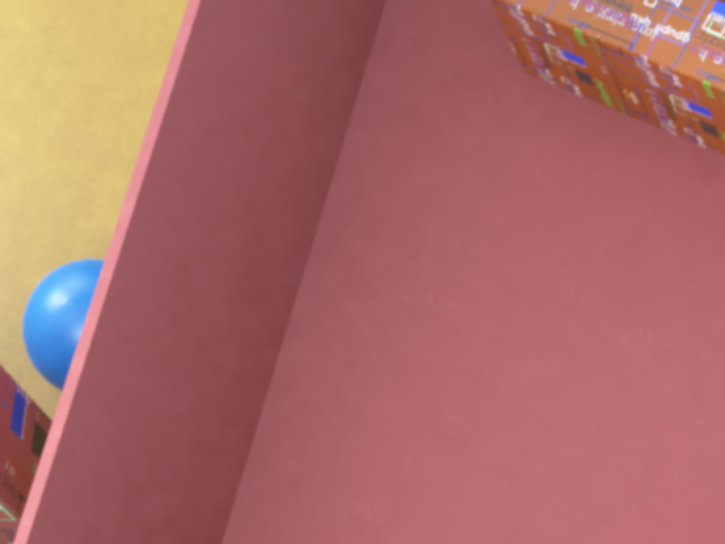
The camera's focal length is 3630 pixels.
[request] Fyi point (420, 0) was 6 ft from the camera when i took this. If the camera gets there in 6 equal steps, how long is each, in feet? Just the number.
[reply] 1
